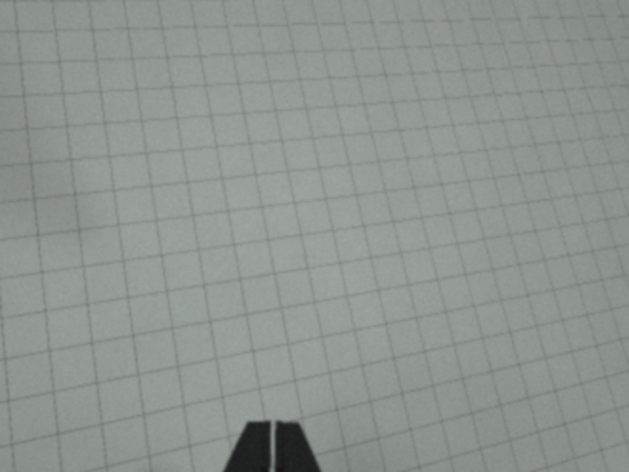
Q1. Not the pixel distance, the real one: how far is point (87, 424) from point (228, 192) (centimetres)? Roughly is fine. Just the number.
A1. 13

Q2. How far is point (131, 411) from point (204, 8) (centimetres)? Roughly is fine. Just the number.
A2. 22

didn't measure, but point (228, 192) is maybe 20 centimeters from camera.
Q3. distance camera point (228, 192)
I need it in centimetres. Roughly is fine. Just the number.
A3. 22

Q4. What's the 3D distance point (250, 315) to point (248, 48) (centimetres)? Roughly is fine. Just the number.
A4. 15

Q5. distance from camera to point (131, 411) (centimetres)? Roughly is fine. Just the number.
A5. 18

